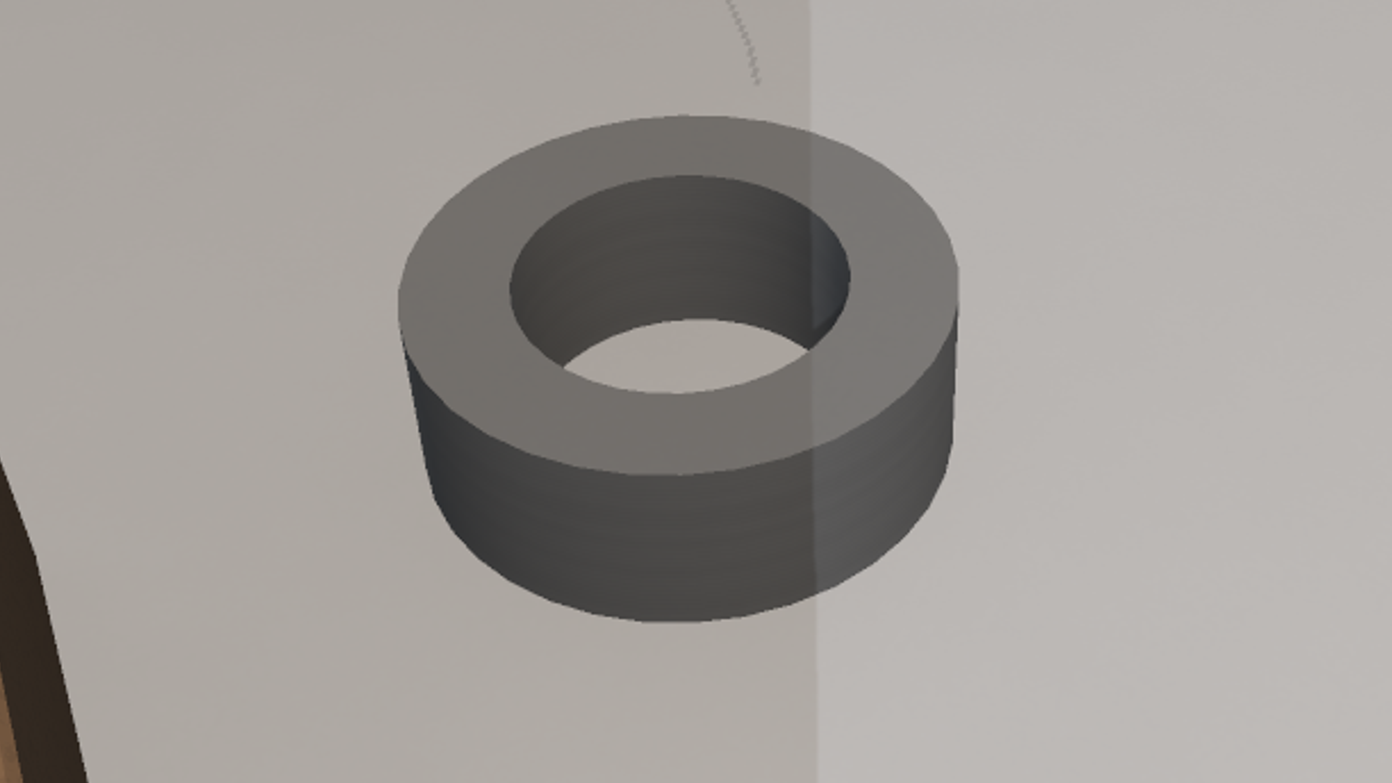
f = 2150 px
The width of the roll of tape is 1.9 in.
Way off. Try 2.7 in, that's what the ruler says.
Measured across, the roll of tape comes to 2.7 in.
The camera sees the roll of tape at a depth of 10.1 in.
